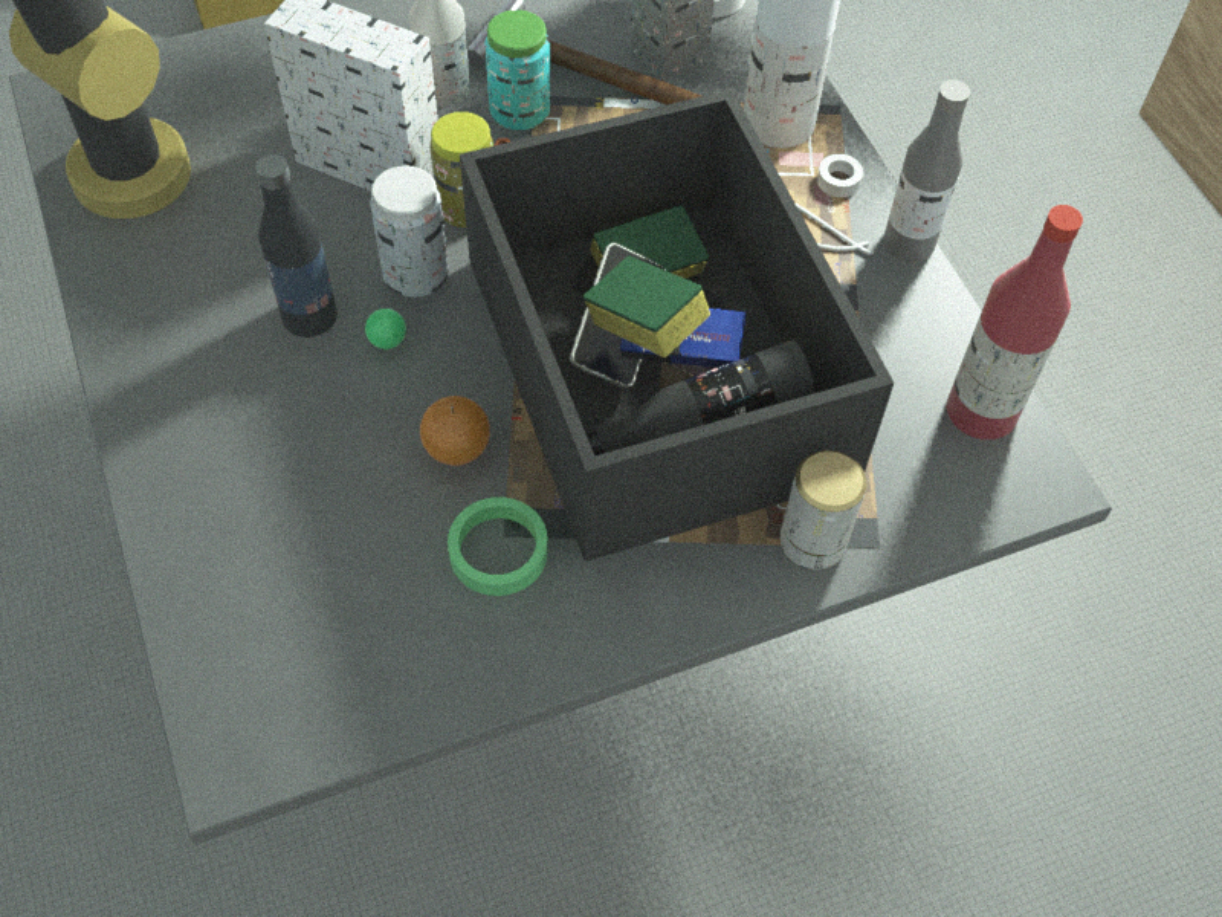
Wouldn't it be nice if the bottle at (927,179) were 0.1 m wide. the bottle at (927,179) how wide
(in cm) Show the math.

Distance from the camera ≈ 150.3 cm
Endpoints: (905, 162), (957, 179)
Span in the image = √((957 - 905)² + (179 - 162)²) = 55 px
Focal length ≈ 1420 px
Actual span = distance from the camera × span in the image / focal length = 150.3 × 55 / 1420 = 5.8 cm
